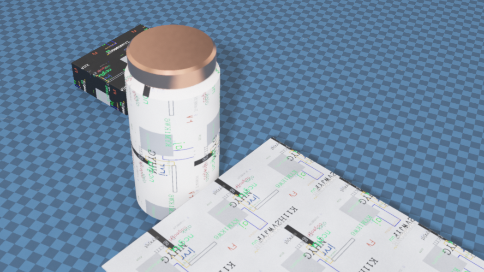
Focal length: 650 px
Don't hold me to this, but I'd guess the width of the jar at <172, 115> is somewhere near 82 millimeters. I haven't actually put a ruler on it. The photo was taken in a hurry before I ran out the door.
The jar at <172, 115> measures 61 millimeters across.
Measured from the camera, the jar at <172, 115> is 418 millimeters away.
